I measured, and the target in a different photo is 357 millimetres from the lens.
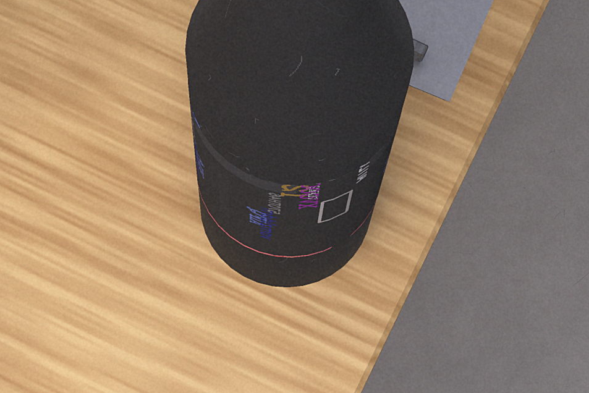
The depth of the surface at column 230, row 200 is 439 millimetres.
